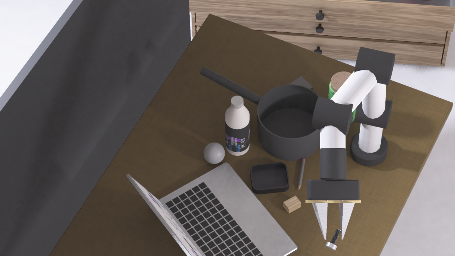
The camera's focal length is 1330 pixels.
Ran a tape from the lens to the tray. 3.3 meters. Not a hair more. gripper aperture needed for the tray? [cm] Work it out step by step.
Distance ≈ 330.0 cm, as given
Edges: (251, 180), (288, 176)
Apparent size = √((288 - 251)² + (180 - 176)²) = 37 px
Real size = distance · apparent size / focal length = 330.0 · 37 / 1330 = 9.2 cm
